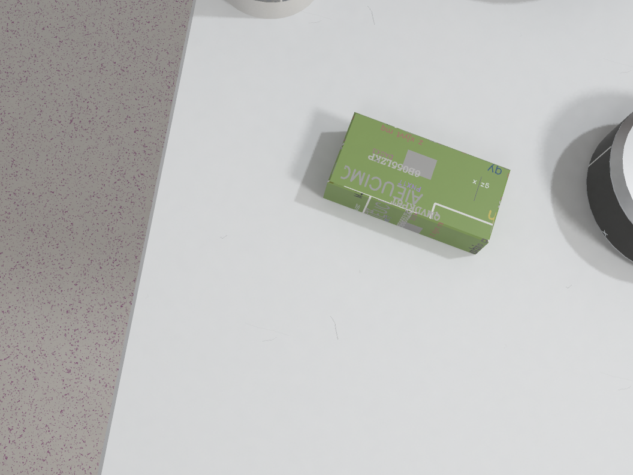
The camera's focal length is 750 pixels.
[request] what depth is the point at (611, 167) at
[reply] About 351 millimeters
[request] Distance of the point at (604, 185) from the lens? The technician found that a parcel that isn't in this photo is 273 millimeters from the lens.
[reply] About 357 millimeters
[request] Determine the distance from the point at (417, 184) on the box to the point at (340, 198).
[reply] About 38 millimeters
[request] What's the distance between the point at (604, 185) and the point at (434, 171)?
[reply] About 83 millimeters
